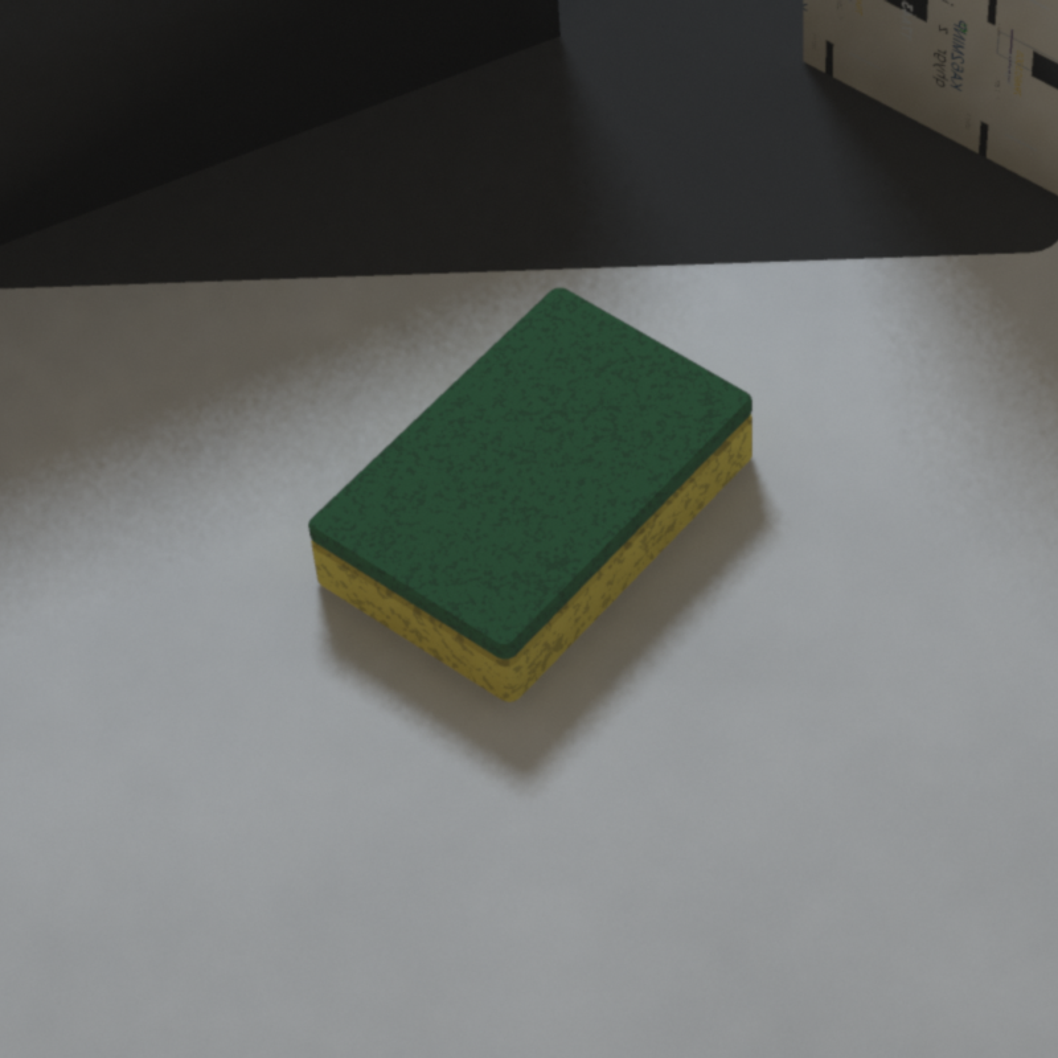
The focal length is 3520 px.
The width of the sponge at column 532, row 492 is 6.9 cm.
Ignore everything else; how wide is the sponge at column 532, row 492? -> 6.9 cm
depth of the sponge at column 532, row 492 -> 87.2 cm
